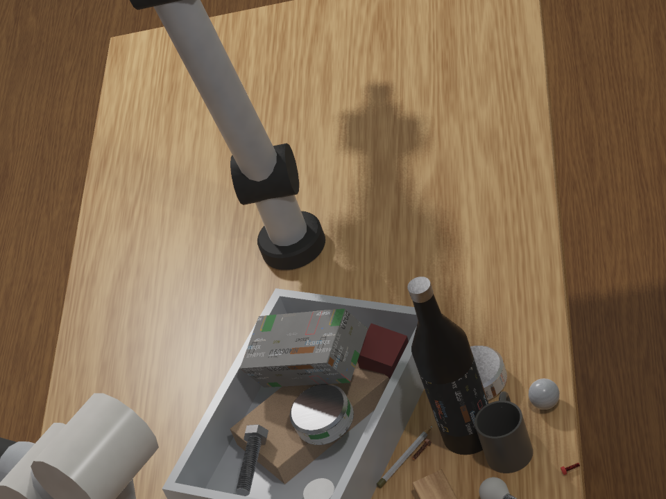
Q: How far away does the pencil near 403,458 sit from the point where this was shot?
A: It's 8.6 feet away.
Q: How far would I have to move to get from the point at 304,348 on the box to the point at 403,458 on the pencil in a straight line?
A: Estimated: 0.7 feet.
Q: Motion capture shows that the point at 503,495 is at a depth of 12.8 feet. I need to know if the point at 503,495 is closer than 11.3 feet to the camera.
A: Nope.
